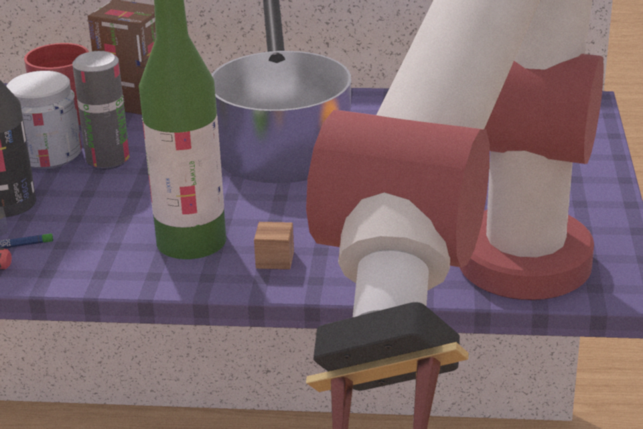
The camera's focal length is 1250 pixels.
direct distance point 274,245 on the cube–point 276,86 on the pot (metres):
0.35
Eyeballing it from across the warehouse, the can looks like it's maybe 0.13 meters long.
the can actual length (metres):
0.14
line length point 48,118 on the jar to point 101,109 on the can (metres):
0.07
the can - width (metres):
0.05
